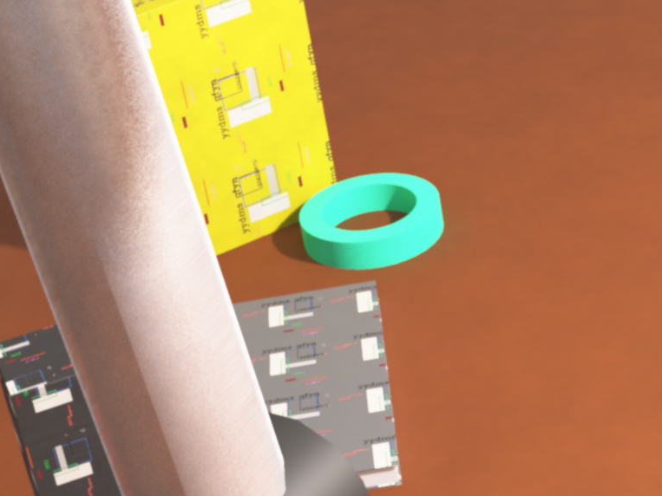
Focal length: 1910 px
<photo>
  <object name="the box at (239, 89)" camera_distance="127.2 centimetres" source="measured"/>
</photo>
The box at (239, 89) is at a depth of 127.2 centimetres.
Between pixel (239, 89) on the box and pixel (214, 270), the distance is 54.3 centimetres.
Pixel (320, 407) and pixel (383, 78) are 48.2 centimetres apart.
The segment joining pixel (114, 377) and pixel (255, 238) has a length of 59.4 centimetres.
